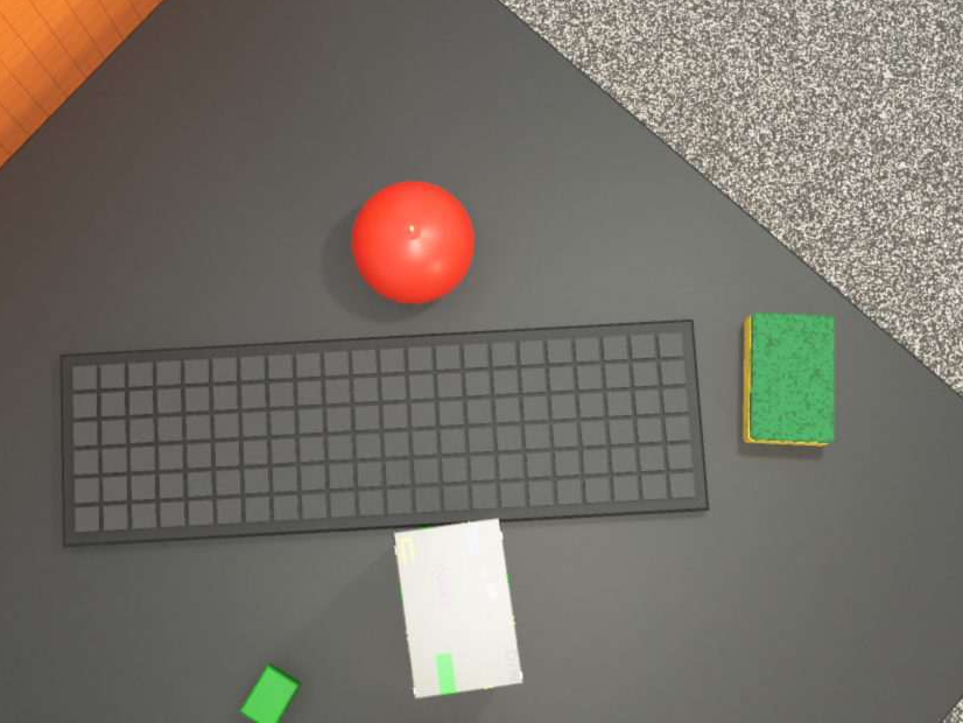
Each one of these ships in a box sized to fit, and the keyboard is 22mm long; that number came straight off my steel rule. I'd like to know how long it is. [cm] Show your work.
22mm can't be right, so I'll go by the picture.
Distance from the camera ≈ 114.6 cm
Opposite edges: (62, 450), (700, 415)
Span in the image = sqrt((700 - 62)^2 + (450 - 415)^2) = 639 px
Focal length ≈ 1690 px
Real span = distance from the camera * span in the image / focal length = 114.6 * 639 / 1690 = 43.3 cm
